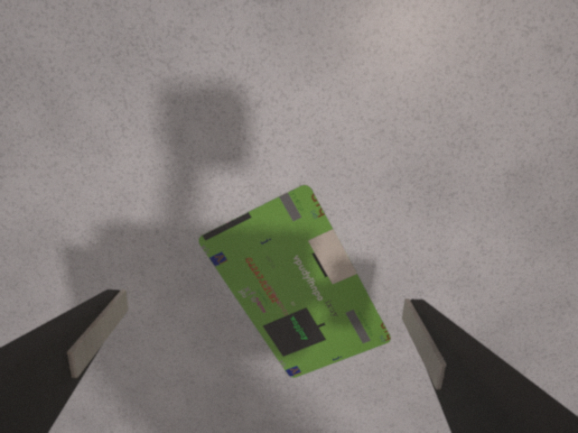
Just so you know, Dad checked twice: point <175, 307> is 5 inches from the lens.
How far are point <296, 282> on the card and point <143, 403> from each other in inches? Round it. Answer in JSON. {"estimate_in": 3}
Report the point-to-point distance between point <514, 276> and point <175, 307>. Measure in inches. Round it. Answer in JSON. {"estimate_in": 4}
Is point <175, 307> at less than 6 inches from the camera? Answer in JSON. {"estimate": true}
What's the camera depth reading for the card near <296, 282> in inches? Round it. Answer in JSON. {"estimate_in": 5}
